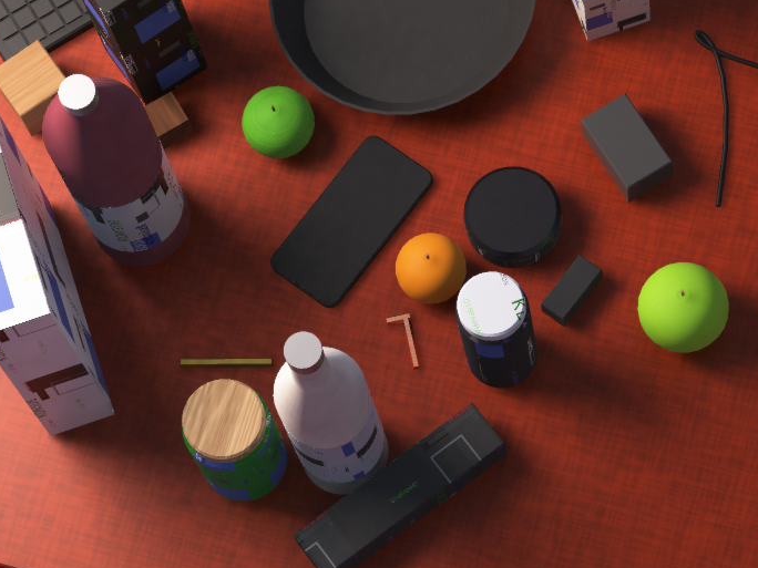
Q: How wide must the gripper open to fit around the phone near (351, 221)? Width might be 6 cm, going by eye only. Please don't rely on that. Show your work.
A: Depth ≈ 288.4 cm
Edges: (320, 196), (383, 246)
Size in the image = √((383 − 320)² + (246 − 196)²) = 80 px
Focal length ≈ 3270 px
True size = depth × size in the image ÷ focal length = 288.4 × 80 ÷ 3270 = 7.1 cm
